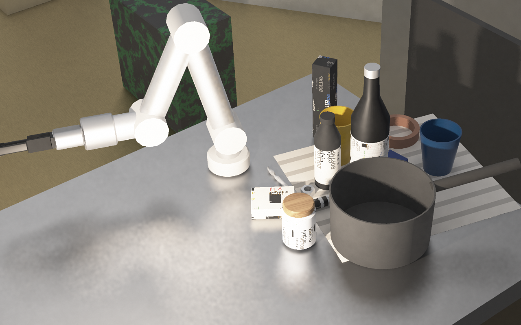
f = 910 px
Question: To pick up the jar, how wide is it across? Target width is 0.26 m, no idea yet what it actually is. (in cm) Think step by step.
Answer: Depth ≈ 173.2 cm
Endpoints: (281, 221), (316, 221)
Size in the image = 316 - 281 = 35 px
True size = depth · size in the image / focal length = 173.2 · 35 / 910 = 6.7 cm
